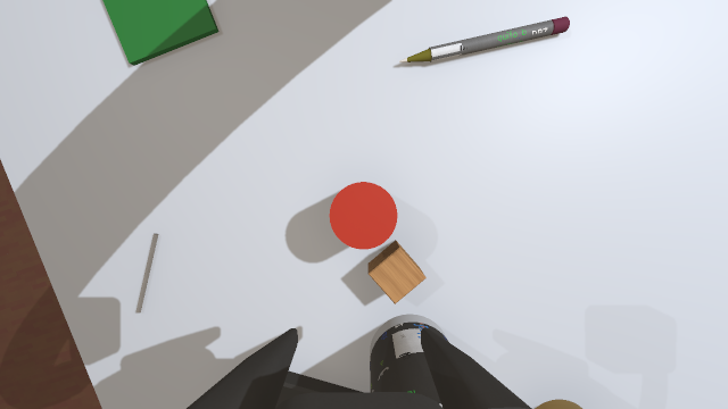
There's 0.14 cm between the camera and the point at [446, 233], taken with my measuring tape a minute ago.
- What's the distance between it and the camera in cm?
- It looks closer to 25.9 cm, so I'd double-check that 0.14 cm.
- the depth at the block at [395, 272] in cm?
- 23 cm.
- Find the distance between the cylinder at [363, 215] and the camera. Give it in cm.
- 20.4 cm.
